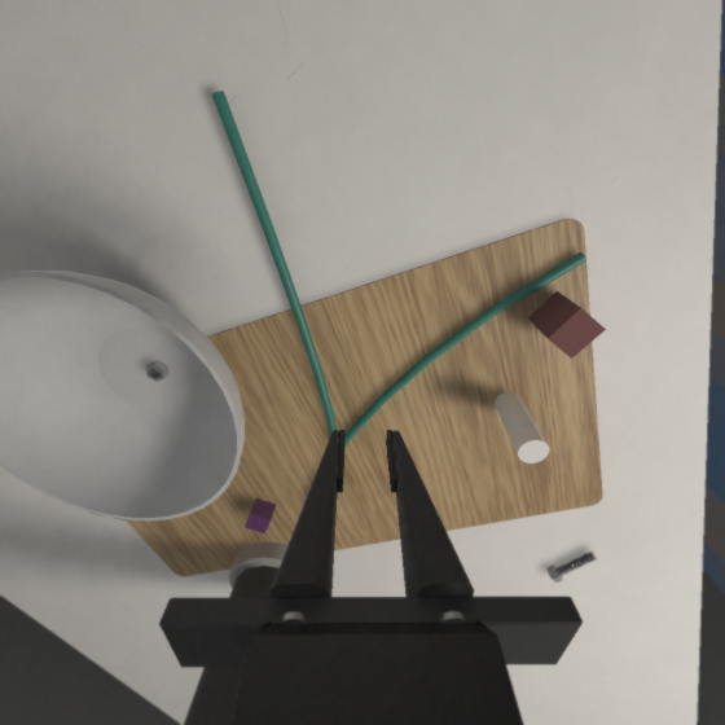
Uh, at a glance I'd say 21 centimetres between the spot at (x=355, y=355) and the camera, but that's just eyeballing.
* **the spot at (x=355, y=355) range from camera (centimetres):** 26
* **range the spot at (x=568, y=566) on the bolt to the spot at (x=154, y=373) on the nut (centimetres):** 41
